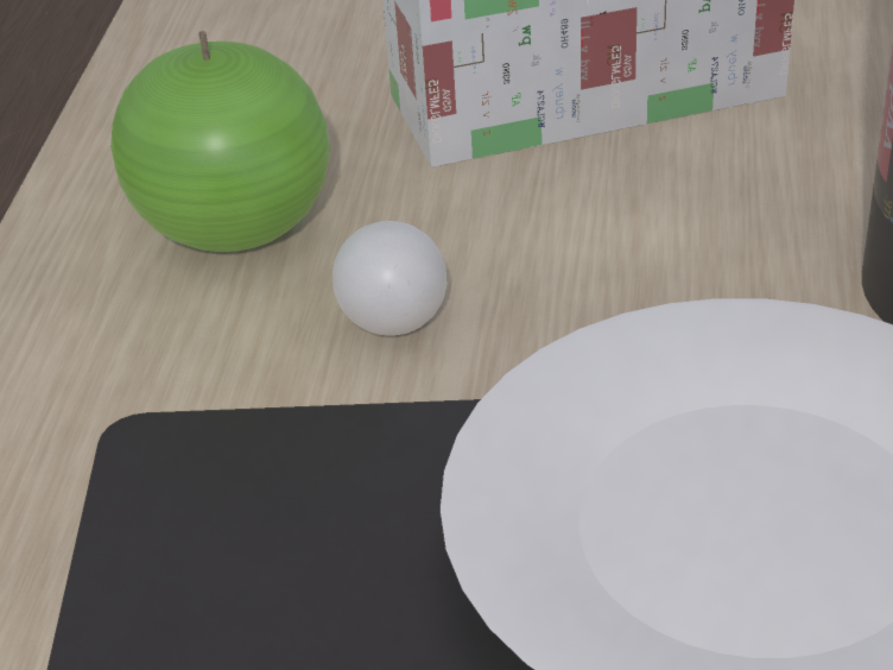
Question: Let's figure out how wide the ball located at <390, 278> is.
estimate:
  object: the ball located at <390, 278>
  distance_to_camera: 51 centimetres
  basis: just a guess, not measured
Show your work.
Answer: Depth ≈ 57.8 cm
Endpoints: (333, 278), (445, 278)
Size in the image = 445 − 333 = 112 px
Focal length ≈ 1690 px
Real size = depth × size in the image ÷ focal length = 57.8 × 112 ÷ 1690 = 3.8 cm
